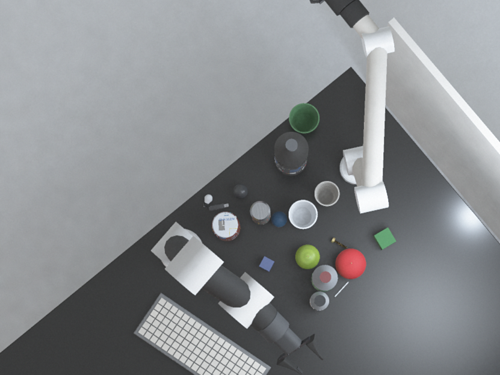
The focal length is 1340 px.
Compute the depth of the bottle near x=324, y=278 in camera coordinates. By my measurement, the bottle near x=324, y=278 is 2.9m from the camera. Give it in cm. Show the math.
Depth ≈ 290.0 cm (given)
So the depth is 290.0 cm.
